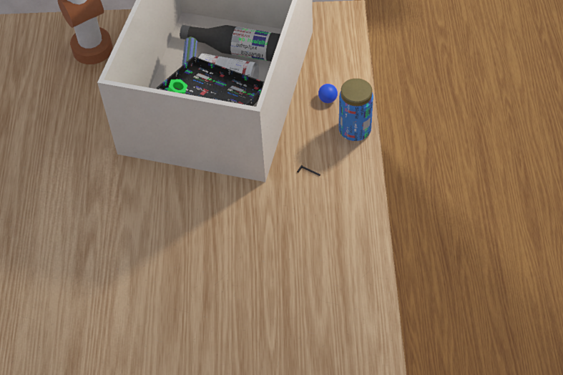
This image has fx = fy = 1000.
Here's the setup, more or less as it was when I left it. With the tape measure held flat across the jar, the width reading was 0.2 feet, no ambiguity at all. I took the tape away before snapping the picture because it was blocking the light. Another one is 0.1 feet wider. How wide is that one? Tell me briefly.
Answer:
It works out to 0.3 feet.
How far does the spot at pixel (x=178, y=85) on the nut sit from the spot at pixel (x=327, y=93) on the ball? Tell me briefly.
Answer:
1 foot
